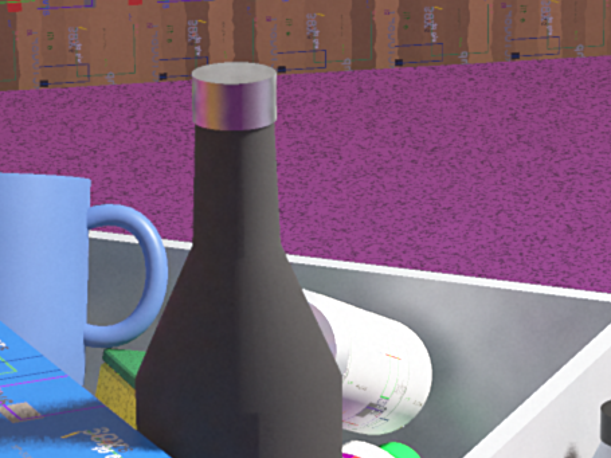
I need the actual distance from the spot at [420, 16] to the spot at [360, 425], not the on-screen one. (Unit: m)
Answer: 3.38 m.
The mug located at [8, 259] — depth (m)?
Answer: 1.59 m.
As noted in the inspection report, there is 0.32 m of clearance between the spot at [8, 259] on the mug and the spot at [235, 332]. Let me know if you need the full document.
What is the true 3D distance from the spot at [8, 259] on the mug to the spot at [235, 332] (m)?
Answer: 0.32 m.
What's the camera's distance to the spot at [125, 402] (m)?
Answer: 1.58 m.
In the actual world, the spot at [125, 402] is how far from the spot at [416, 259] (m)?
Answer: 2.54 m.
